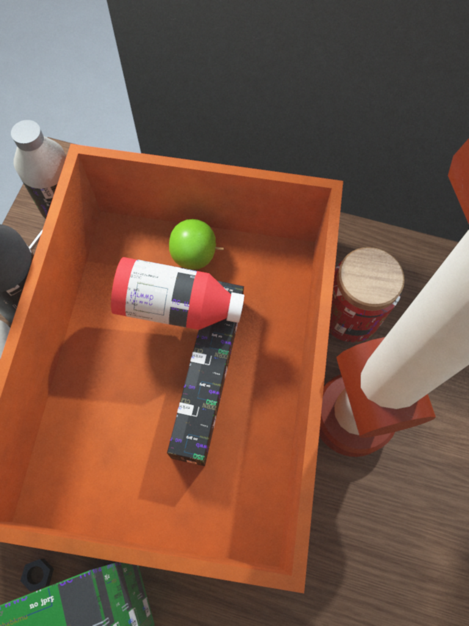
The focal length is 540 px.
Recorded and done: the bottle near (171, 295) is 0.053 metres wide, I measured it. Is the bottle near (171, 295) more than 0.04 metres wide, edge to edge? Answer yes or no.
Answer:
yes
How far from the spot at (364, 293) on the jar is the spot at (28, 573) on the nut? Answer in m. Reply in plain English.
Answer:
I get 0.389 metres.
